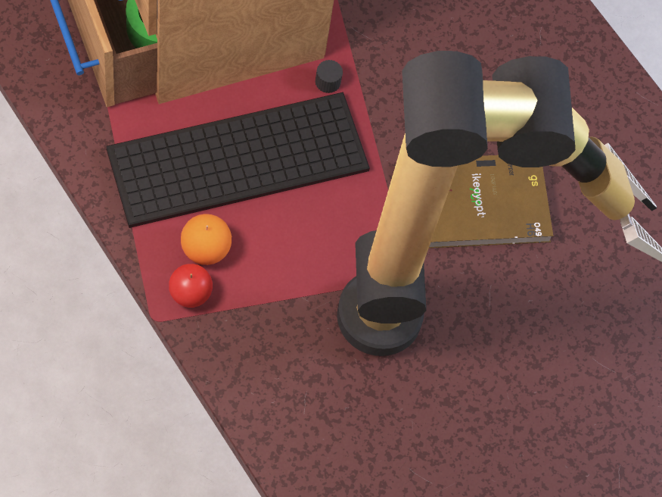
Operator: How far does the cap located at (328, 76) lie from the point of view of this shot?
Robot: Roughly 2.82 meters.
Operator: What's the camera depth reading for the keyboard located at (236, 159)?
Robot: Looks like 2.77 meters.
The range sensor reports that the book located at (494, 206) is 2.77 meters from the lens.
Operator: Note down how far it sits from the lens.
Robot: That's 2.77 meters.
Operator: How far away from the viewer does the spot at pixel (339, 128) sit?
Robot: 2.81 meters from the camera.
